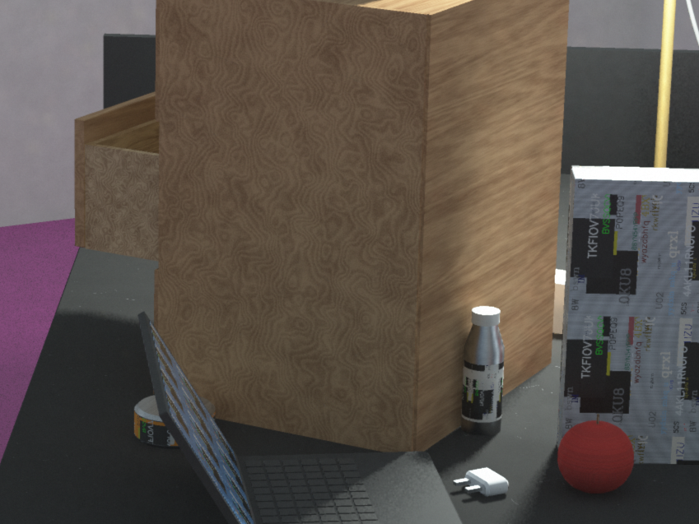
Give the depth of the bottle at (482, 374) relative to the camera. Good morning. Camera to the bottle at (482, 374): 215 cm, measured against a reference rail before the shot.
215 cm
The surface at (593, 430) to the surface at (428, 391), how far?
16 cm
